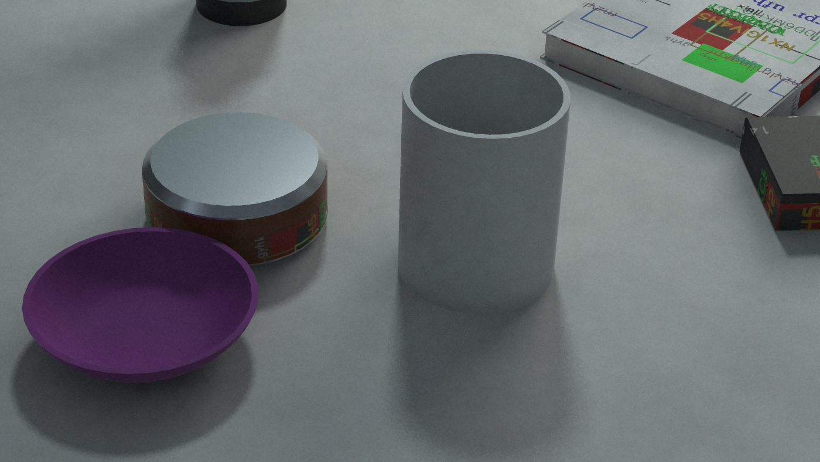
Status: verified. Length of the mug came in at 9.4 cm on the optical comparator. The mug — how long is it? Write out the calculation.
Actual size ≈ 9.4 cm (given)
There's nothing to calculate: the length is 9.4 cm.
